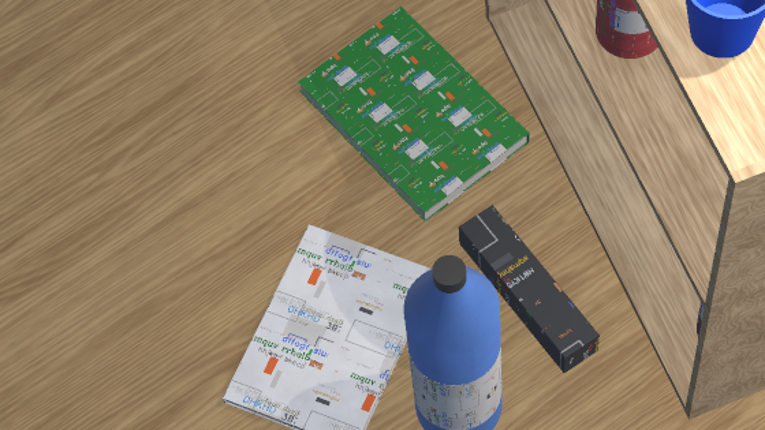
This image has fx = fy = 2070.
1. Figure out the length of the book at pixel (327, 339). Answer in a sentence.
I'd put the book at pixel (327, 339) at 21 cm.
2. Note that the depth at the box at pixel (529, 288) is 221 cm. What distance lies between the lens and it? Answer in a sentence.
The depth is 221 cm.
